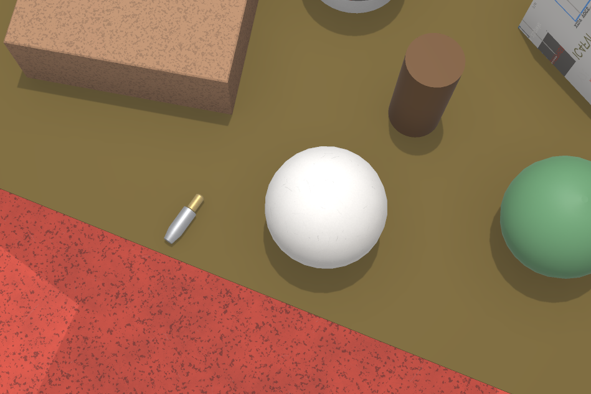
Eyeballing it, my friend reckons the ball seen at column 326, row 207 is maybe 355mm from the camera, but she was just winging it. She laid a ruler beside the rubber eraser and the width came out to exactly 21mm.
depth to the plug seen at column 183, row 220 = 475mm
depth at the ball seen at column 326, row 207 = 419mm
